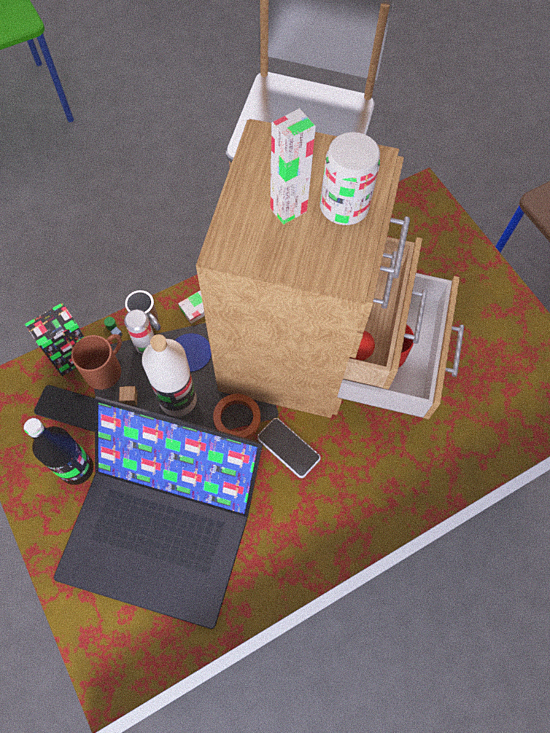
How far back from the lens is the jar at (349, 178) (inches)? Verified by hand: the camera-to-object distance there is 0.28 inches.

I think there's been a mix-up: it looks like 37.4 inches, not 0.28 inches.

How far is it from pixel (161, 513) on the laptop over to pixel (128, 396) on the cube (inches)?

11 inches

